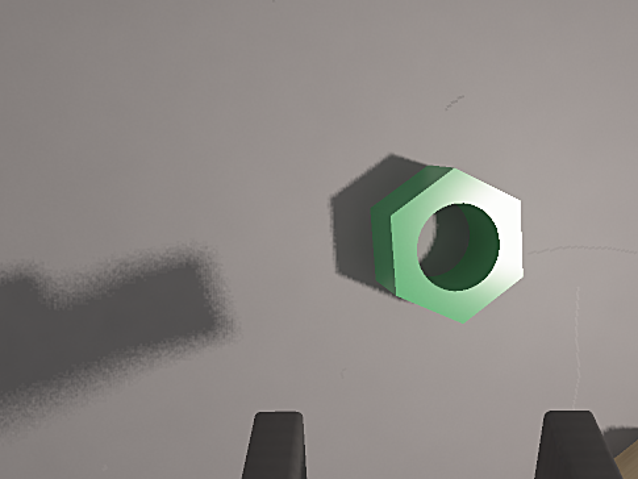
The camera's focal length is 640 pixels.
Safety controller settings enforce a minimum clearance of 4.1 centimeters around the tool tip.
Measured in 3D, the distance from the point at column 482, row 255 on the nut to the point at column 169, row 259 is 9.1 centimeters.
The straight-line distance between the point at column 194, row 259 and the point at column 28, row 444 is 6.8 centimeters.
